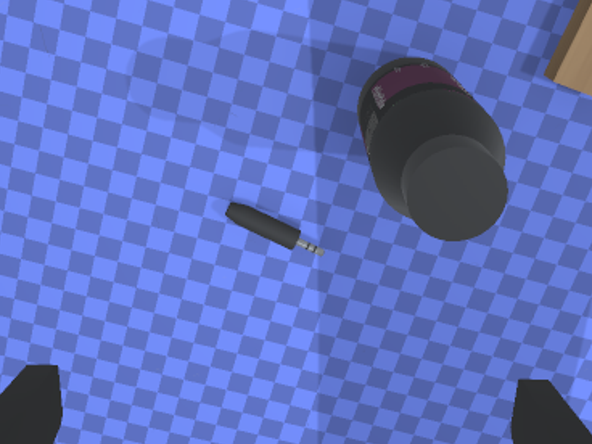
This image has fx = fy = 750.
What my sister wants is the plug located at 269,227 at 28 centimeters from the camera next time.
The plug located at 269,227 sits 33 centimeters from the camera.
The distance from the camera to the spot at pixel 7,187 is 33.4 centimeters.
